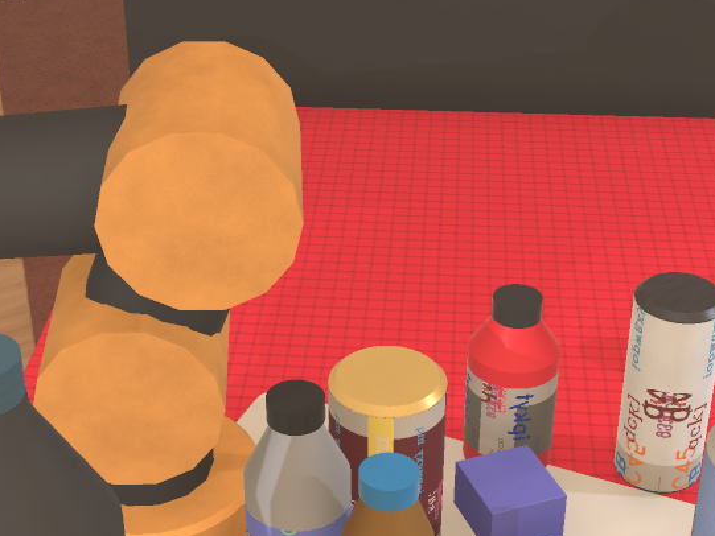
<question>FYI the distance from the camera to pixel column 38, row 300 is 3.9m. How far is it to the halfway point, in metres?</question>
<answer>1.95</answer>
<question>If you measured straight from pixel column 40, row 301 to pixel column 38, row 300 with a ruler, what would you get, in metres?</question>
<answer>0.008</answer>
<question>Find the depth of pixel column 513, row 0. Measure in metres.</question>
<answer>1.833</answer>
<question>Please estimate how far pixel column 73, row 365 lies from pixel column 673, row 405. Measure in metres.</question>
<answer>0.484</answer>
